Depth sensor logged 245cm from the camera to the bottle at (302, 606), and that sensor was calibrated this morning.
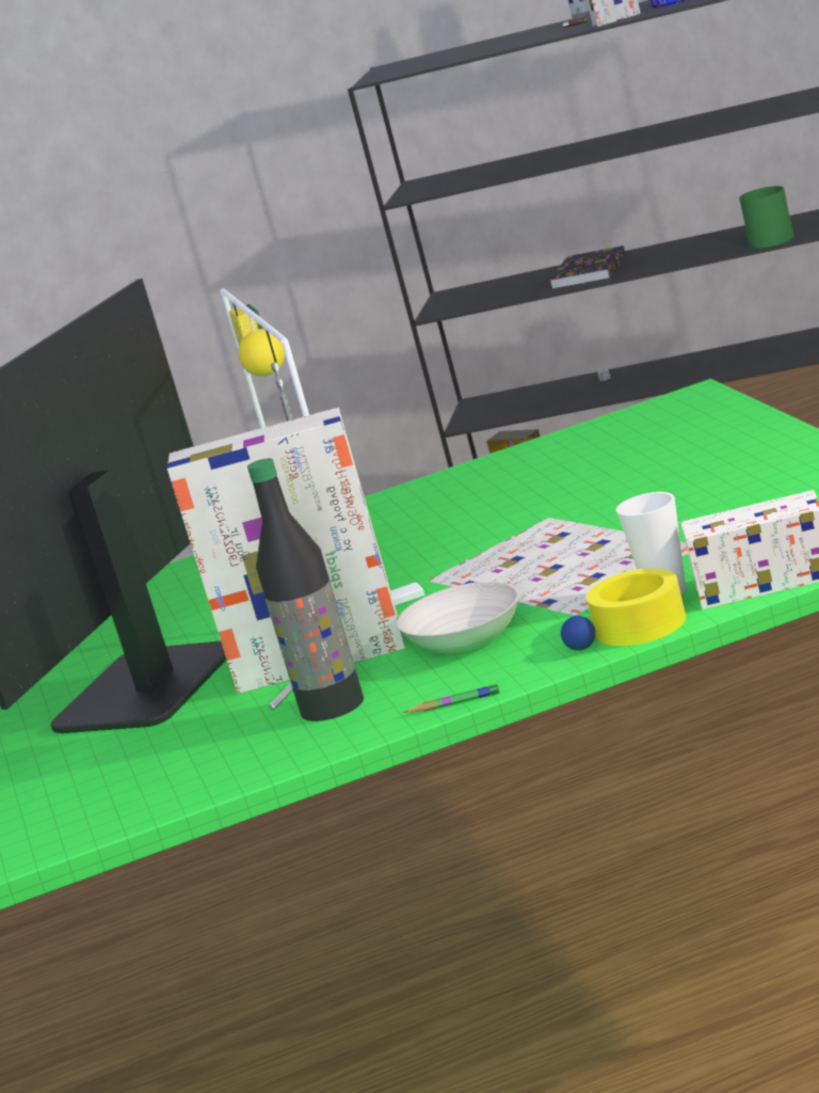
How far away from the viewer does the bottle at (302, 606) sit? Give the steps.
Distance from the camera ≈ 245.0 cm (from the question)
Answer: 245.0 cm
